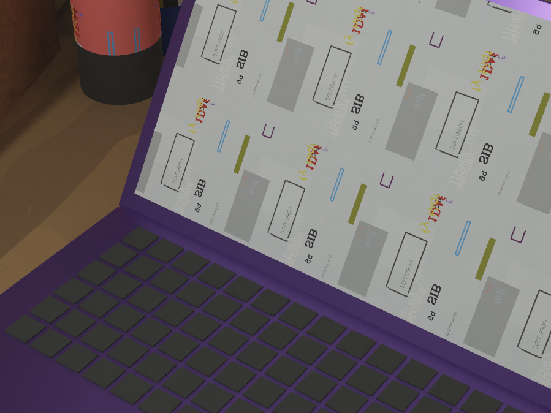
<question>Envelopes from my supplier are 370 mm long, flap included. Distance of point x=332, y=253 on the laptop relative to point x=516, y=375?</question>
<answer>123 mm</answer>
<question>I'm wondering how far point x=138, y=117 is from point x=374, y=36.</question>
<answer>236 mm</answer>
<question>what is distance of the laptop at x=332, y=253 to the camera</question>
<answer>695 mm</answer>
